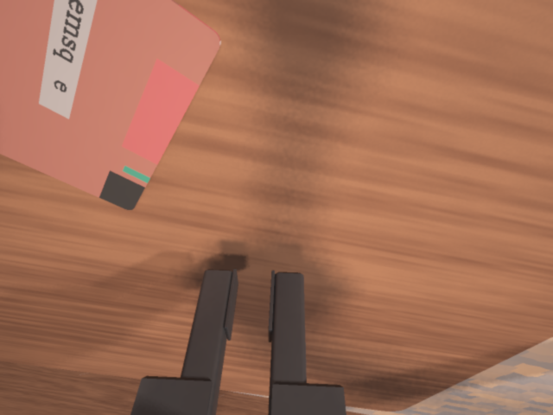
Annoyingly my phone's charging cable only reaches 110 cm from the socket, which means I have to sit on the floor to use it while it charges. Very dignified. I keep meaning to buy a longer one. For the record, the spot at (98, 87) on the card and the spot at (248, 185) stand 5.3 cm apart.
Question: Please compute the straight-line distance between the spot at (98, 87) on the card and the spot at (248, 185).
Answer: 5.3 cm

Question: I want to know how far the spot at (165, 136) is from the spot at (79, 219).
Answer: 6.2 cm

